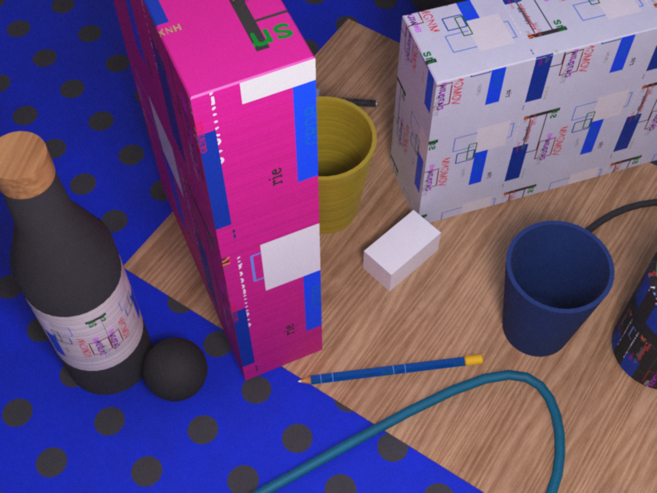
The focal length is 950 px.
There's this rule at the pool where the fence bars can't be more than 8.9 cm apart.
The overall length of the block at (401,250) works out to 5.7 cm.
